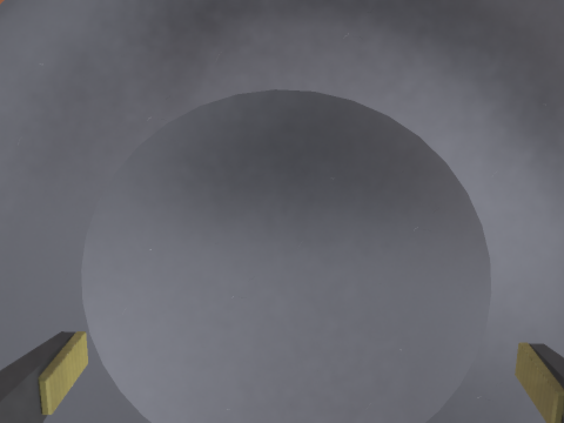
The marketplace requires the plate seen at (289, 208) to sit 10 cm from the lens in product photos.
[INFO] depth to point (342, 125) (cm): 18
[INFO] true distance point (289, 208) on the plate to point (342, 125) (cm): 3
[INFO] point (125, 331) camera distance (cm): 20
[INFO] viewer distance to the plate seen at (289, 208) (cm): 19
